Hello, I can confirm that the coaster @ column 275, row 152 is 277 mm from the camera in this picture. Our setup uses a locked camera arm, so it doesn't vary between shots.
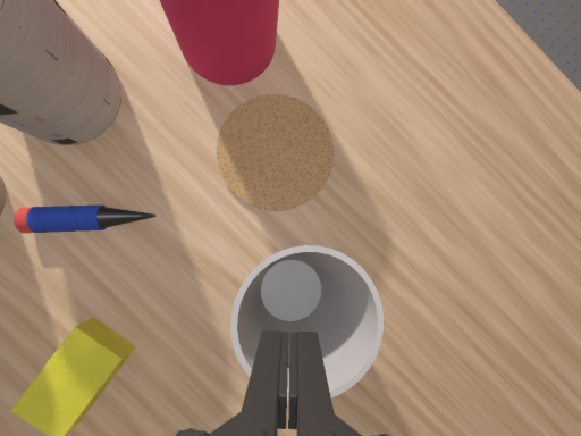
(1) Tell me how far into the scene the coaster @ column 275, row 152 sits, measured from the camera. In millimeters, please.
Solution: 277 mm
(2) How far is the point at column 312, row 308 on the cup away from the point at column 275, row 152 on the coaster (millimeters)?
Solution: ~140 mm
